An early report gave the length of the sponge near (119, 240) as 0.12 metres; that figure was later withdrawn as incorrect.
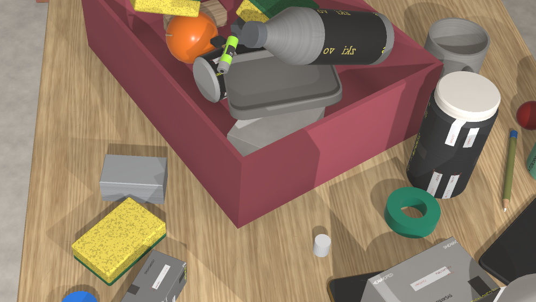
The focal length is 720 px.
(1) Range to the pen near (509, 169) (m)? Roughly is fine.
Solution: 0.91
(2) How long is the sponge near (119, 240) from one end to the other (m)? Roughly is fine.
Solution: 0.1
